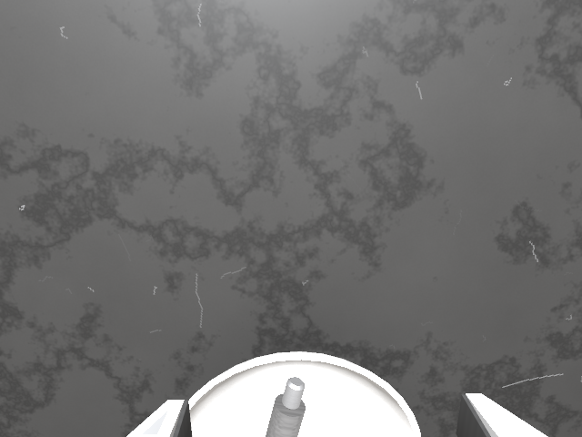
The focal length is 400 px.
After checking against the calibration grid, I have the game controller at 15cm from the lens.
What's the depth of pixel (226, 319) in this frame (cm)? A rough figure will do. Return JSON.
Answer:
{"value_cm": 20}
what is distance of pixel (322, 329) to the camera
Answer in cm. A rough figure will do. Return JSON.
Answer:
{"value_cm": 21}
